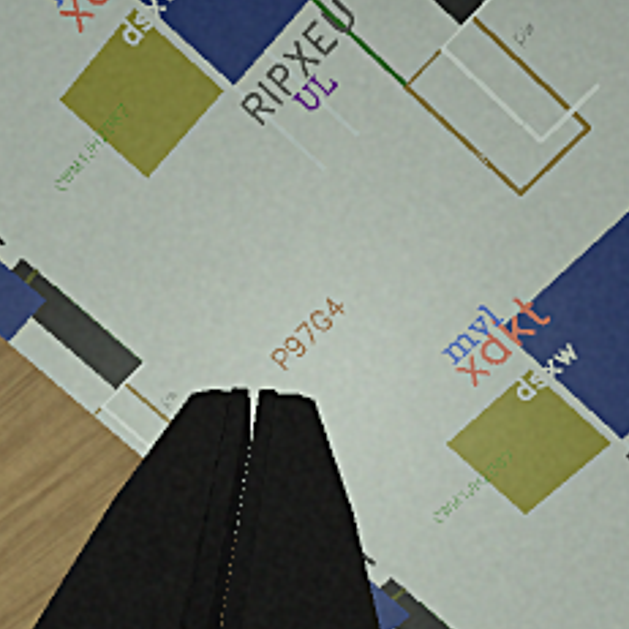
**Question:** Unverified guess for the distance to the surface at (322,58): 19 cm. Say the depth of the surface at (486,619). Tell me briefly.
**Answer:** The surface at (486,619) sits about 23.1 cm away.

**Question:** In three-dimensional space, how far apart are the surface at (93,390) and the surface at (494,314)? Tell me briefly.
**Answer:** My estimate is 9.9 cm.

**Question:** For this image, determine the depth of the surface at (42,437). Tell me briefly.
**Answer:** 22.9 cm, roughly.

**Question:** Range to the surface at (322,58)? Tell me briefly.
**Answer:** Roughly 18.1 cm from the viewpoint.

